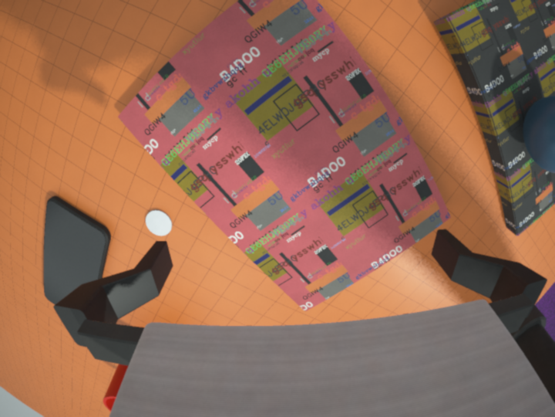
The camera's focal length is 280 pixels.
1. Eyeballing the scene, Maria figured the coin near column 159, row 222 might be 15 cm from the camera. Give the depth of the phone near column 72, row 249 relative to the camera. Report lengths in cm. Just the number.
20
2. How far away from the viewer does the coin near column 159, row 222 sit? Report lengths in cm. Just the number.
20
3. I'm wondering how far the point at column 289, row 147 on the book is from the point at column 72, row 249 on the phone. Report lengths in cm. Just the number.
20
